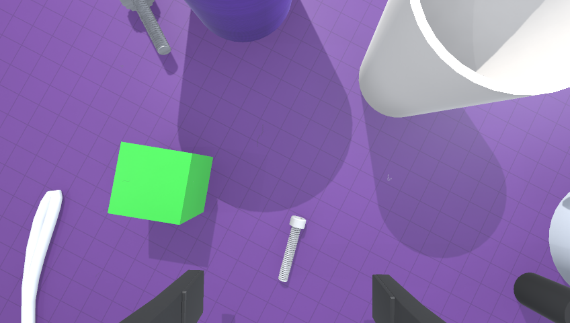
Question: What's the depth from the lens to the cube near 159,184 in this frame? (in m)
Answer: 0.114

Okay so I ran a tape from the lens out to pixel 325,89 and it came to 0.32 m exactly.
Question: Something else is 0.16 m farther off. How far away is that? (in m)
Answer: 0.48

